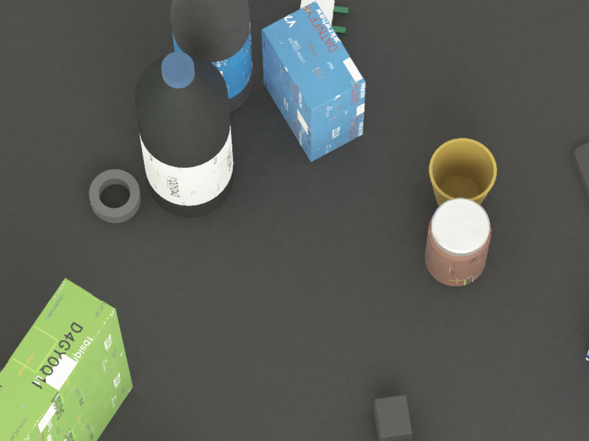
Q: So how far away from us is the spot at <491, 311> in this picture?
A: 9.5 feet
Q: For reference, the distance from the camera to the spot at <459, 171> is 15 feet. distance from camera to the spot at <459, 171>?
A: 15 feet
